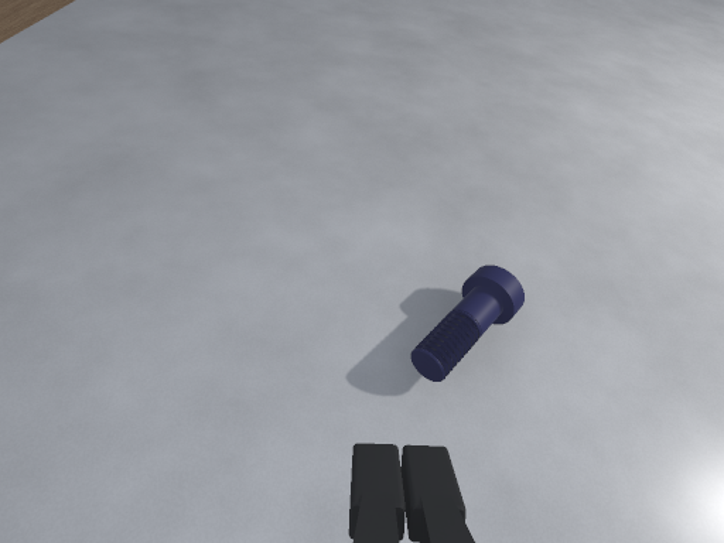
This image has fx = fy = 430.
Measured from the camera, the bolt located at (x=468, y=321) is 0.17 m away.
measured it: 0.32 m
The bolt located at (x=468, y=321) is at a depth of 0.32 m.
